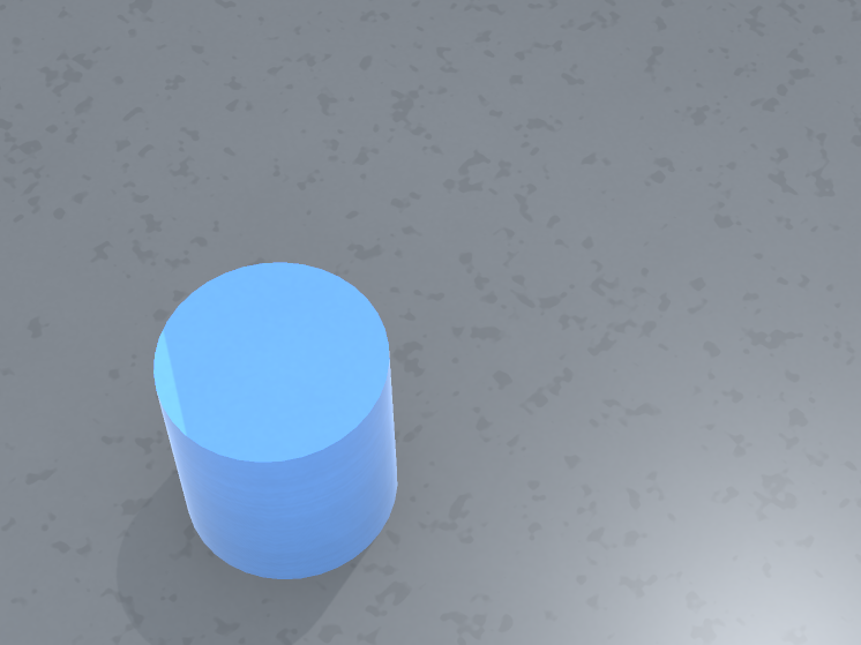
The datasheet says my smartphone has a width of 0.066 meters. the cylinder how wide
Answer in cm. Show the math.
Distance from the camera: about 19.2 cm
Opposite edges: (172, 447), (391, 393)
Apparent size = sqrt((391 - 172)^2 + (447 - 393)^2) = 226 px
Focal length: about 1870 px
Actual size = distance from the camera * apparent size / focal length = 19.2 * 226 / 1870 = 2.3 cm
